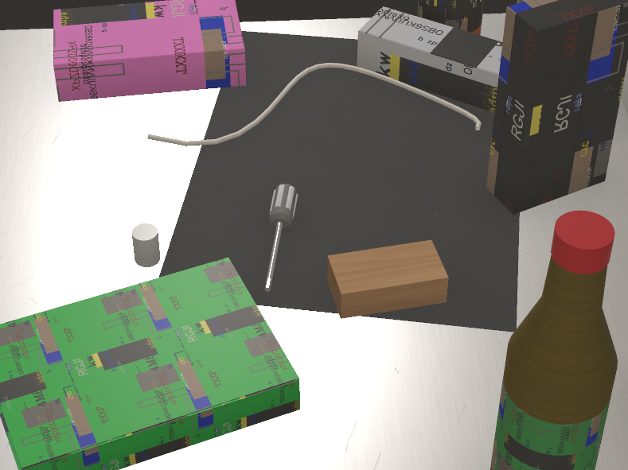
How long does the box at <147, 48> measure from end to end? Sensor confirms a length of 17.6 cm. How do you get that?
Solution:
Actual size = 17.6 cm (from the question)
Answer: 17.6 cm
